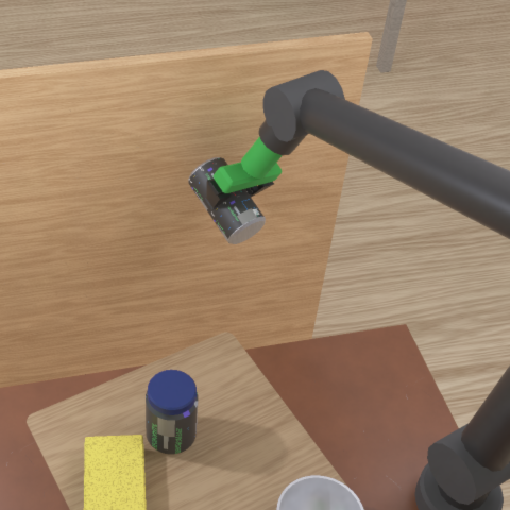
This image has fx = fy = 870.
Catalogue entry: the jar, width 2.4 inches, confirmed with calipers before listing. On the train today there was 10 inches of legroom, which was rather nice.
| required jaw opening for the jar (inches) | 2.4 |
